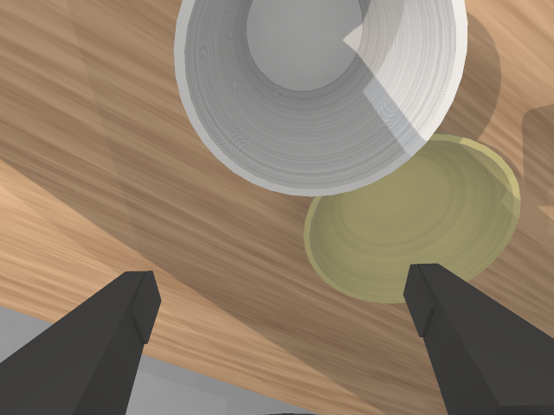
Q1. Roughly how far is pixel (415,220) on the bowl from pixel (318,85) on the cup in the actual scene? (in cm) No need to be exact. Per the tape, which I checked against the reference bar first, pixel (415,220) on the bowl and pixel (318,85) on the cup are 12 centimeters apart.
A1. 12

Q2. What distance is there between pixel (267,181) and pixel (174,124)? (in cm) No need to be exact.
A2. 11

